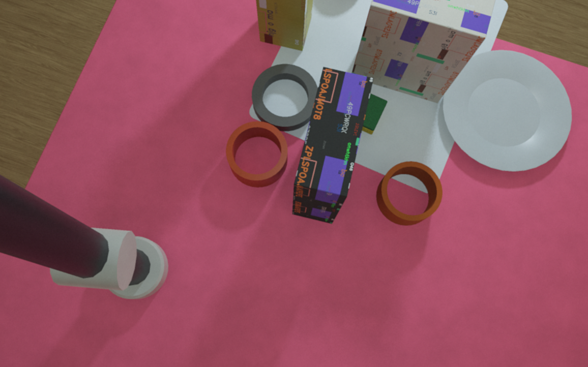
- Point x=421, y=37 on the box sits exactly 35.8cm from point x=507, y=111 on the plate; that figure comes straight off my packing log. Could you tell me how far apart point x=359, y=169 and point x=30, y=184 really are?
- 73.9cm
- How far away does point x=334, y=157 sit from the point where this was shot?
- 87.2cm
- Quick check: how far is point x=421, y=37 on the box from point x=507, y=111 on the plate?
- 35.8cm
